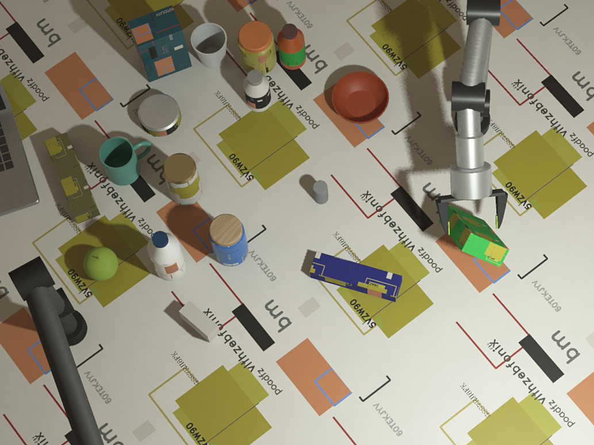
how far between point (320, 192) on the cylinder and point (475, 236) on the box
0.4 metres
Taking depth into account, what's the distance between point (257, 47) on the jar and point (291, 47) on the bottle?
0.07 metres
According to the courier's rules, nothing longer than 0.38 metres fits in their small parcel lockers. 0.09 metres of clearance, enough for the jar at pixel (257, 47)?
Yes
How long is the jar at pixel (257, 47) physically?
0.11 metres
